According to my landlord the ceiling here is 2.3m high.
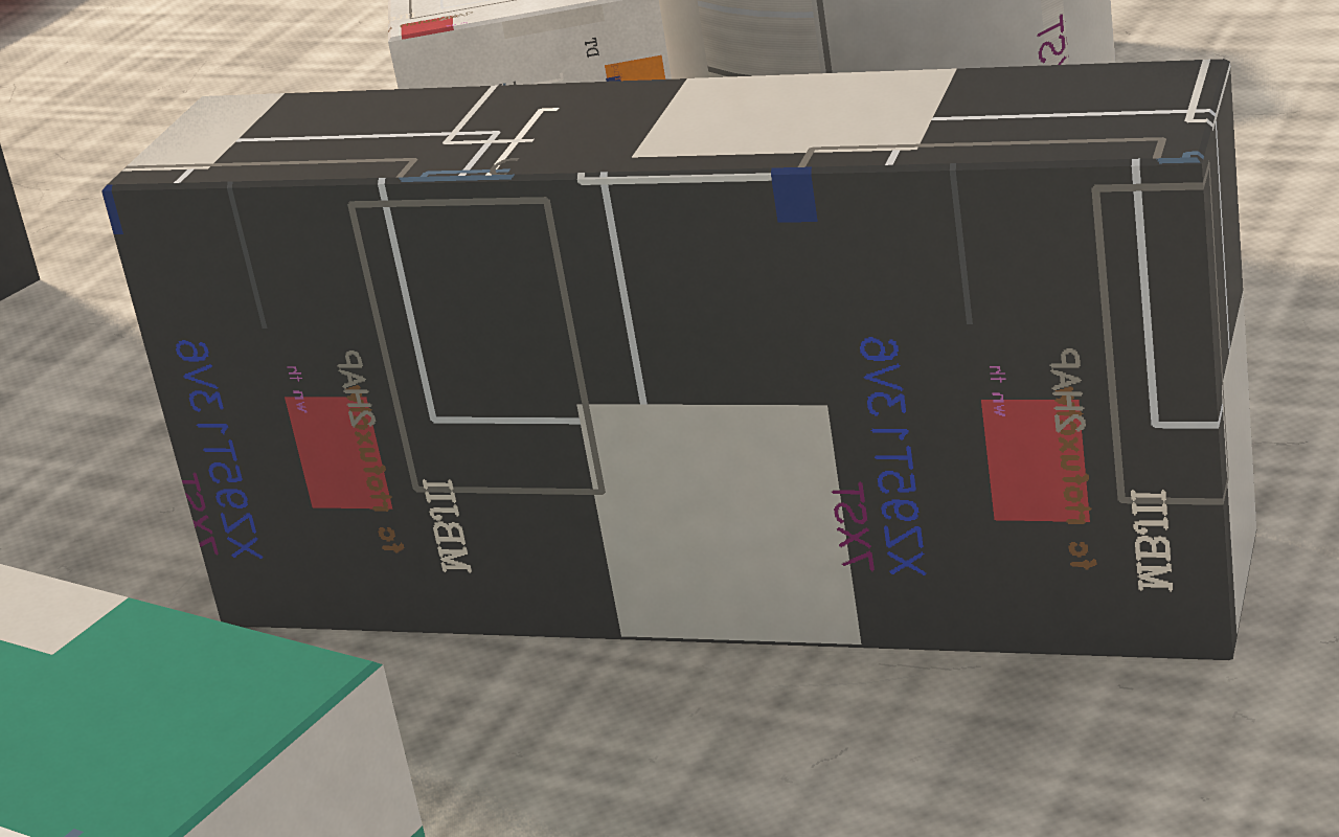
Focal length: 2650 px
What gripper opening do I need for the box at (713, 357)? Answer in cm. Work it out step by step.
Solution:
Distance ≈ 44.8 cm
Edges: (668, 80), (689, 641)
Span in the image = √((689 − 668)² + (641 − 80)²) = 561 px
Actual span = distance × span in the image ÷ focal length = 44.8 × 561 ÷ 2650 = 9.5 cm
